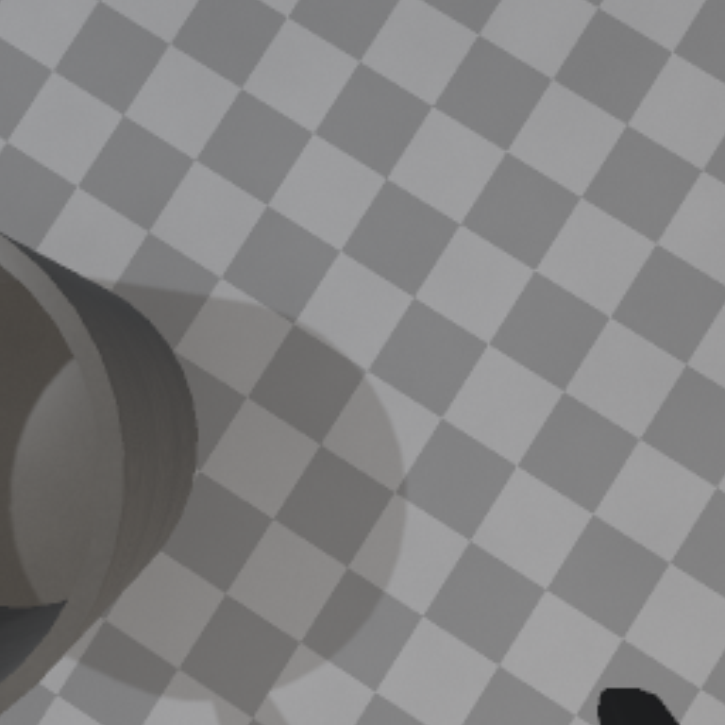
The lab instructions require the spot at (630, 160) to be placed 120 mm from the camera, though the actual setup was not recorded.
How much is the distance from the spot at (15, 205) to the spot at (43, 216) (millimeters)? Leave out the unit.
7

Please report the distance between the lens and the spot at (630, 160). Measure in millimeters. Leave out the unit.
215

